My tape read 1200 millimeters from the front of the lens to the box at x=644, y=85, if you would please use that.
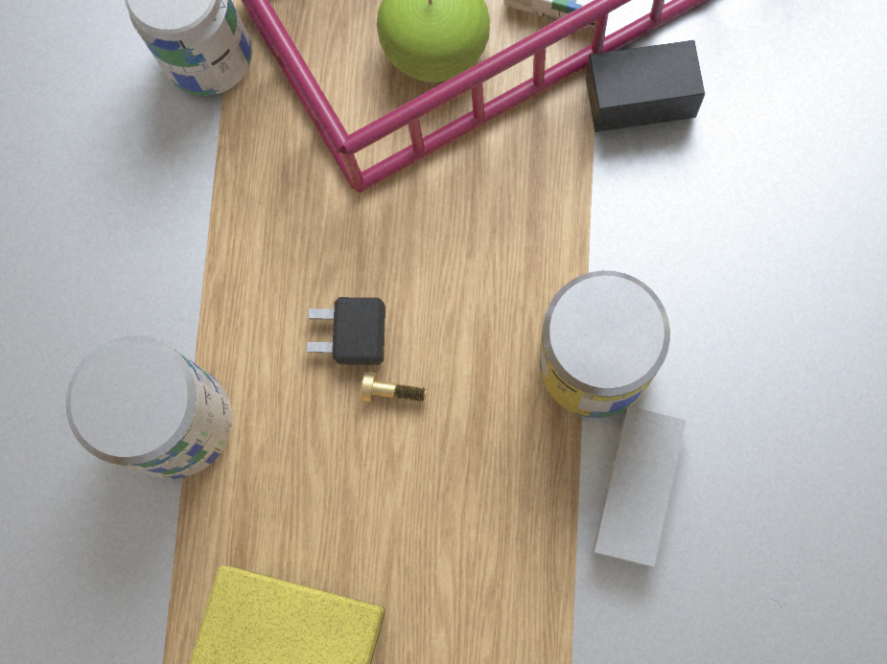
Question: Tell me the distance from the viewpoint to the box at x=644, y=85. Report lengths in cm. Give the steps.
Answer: Distance from the camera ≈ 120.0 cm, as given
No estimate is needed, so the answer is 120.0 cm.
